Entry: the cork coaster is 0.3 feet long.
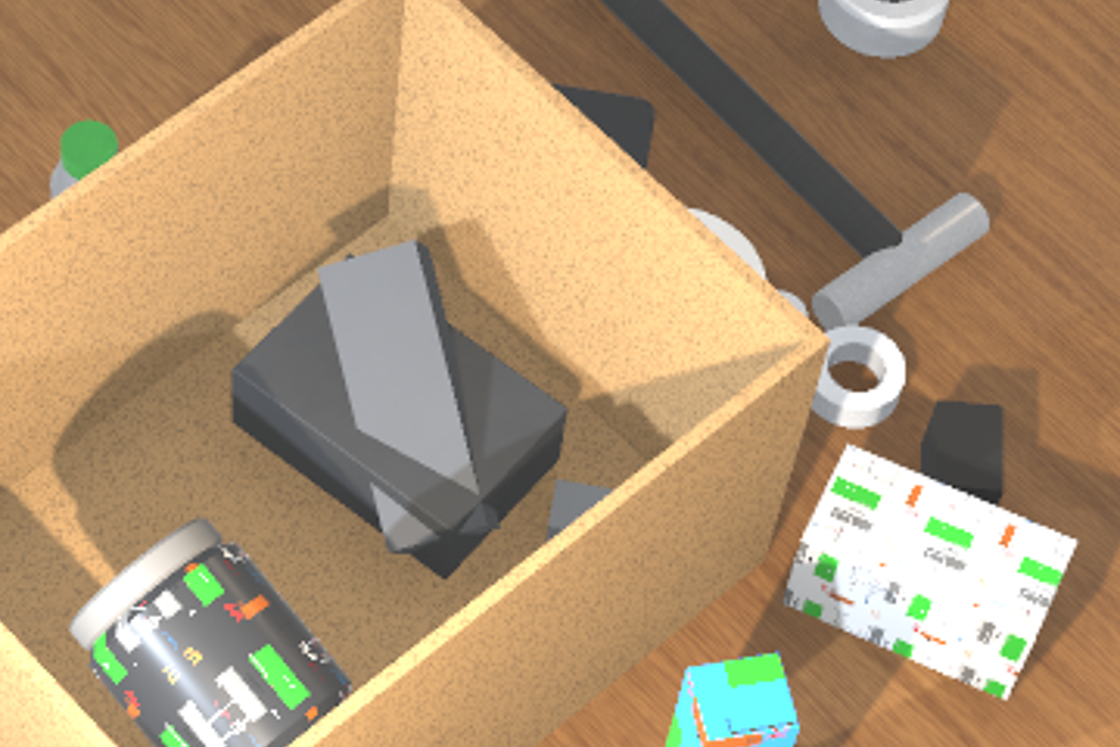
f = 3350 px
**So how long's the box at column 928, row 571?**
roughly 0.4 feet

